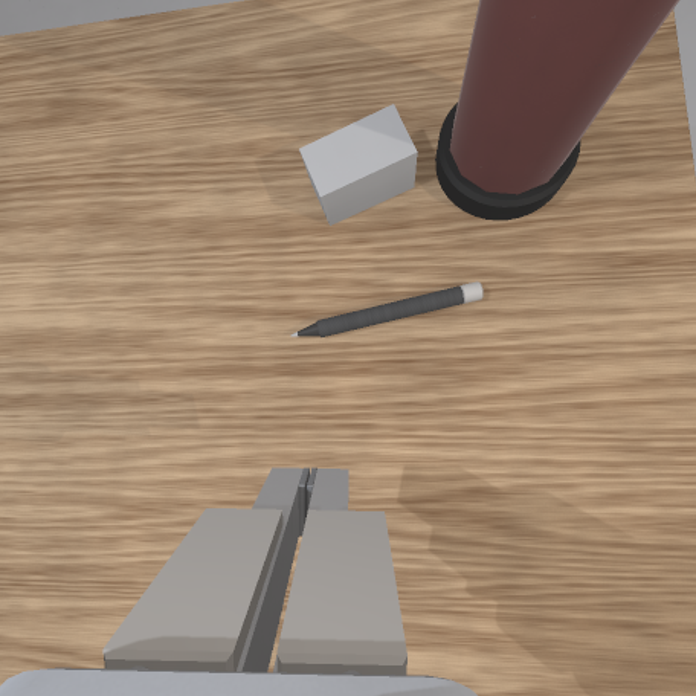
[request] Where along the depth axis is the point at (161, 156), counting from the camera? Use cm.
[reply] 30.5 centimetres
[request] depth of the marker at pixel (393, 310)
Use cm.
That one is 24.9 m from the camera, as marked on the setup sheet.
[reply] About 24.9 centimetres, going by the photo. Is 24.9 m a typo?
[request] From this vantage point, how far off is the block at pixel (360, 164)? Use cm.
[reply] 24.2 centimetres
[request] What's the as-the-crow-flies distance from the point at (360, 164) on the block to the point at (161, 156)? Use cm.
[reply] 17.1 centimetres
